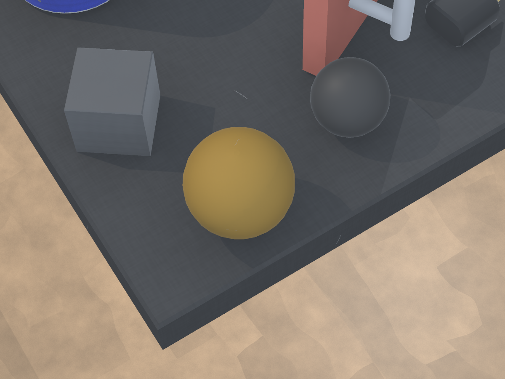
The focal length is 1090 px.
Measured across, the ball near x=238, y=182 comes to 5.5 cm.
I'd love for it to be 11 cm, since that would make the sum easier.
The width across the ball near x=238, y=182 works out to 5.5 cm.
